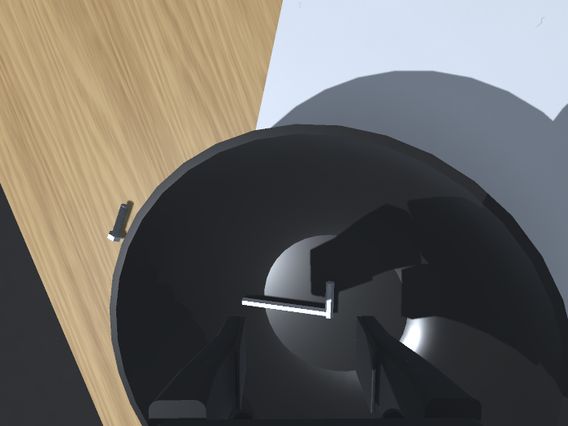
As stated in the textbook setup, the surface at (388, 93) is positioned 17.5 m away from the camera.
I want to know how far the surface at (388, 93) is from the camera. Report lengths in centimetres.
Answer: About 17.5 cm, going by the photo. Is 17.5 m a typo?
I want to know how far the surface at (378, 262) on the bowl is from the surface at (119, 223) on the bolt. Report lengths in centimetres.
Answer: About 13.1 cm.
